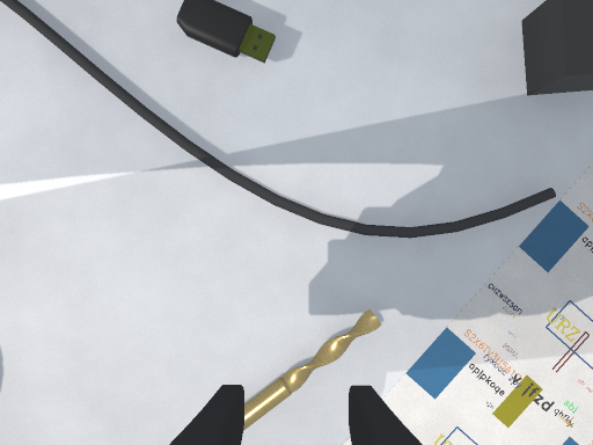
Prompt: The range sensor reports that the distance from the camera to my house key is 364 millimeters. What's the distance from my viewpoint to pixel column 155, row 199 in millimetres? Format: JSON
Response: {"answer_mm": 231}

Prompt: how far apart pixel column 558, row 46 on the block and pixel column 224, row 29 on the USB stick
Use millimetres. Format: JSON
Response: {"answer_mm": 134}

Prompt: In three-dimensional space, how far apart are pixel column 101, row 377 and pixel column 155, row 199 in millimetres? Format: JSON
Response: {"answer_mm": 82}

